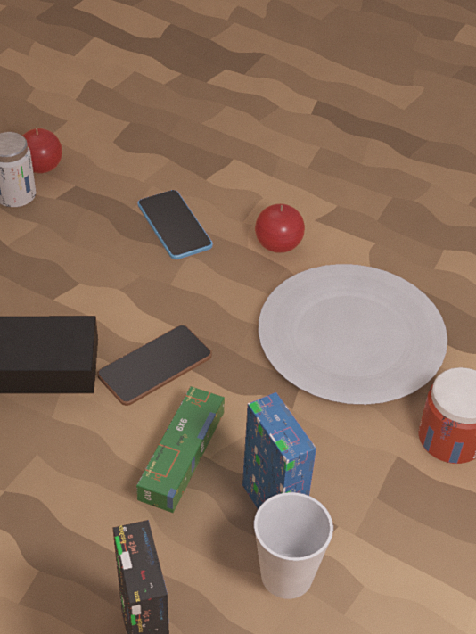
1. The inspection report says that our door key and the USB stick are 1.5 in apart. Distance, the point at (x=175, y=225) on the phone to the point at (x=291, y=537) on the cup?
23.3 in
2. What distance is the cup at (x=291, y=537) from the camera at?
49 in
